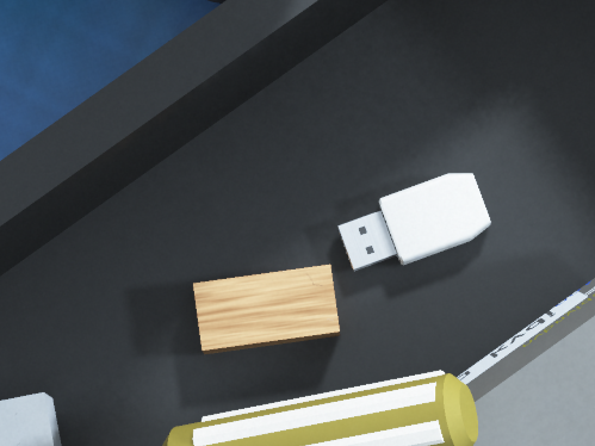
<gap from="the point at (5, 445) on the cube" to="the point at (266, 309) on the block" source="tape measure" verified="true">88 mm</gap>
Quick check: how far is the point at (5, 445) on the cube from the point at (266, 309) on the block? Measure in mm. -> I get 88 mm.
